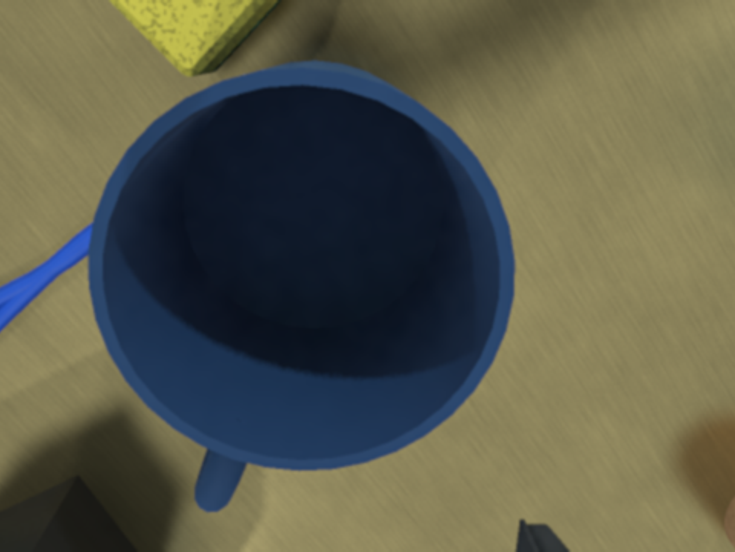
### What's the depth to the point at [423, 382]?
16 centimetres

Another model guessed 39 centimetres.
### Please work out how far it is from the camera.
16 centimetres

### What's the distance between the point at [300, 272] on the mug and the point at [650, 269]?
11 centimetres

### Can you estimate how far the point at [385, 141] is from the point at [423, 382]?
8 centimetres

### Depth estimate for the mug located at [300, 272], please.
21 centimetres

